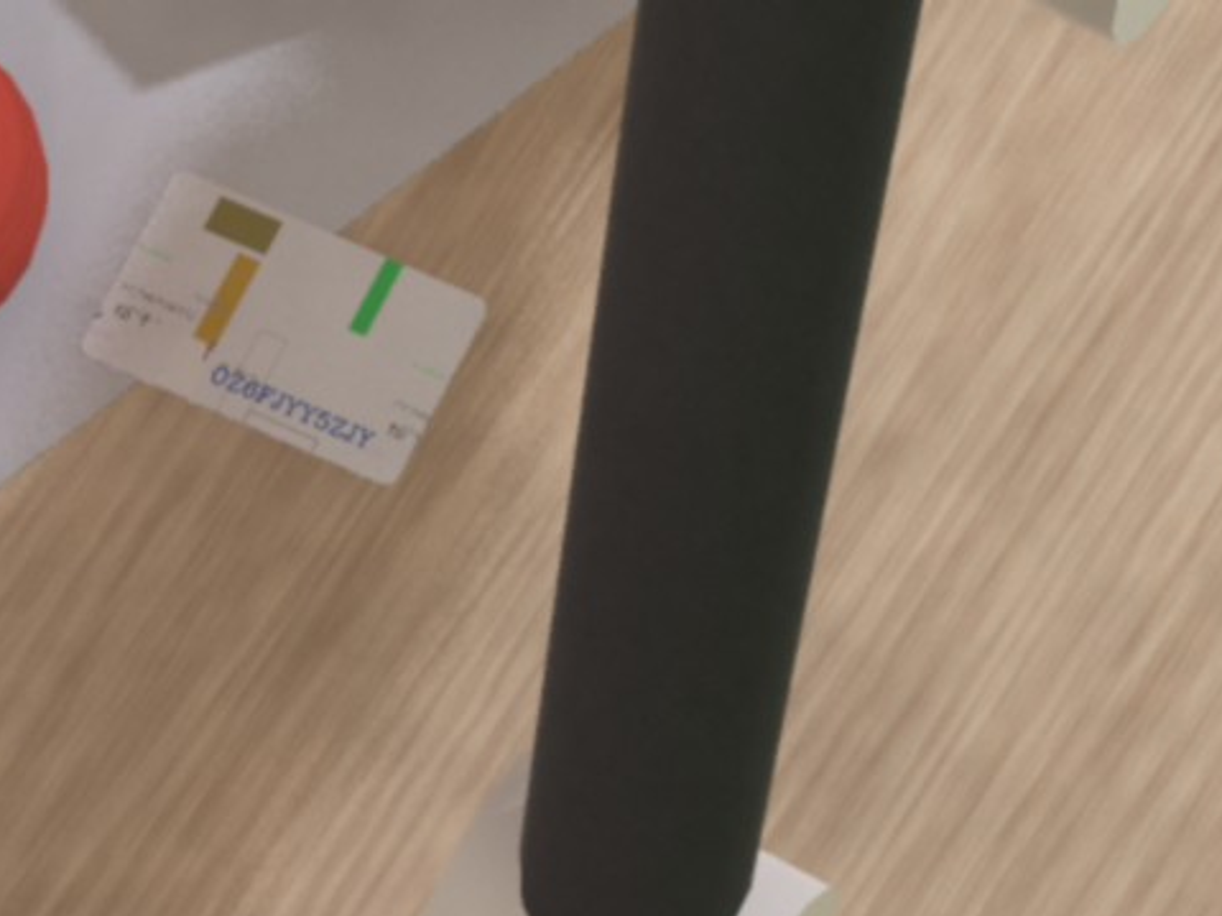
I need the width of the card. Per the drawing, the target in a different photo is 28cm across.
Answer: Around 5cm
